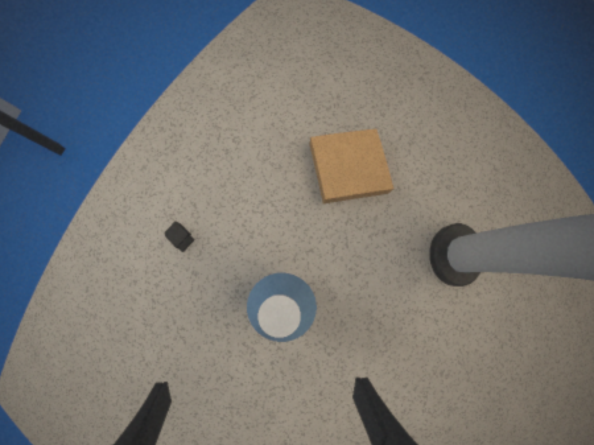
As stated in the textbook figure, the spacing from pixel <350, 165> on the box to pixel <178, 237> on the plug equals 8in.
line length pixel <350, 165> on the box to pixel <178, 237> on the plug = 8in.
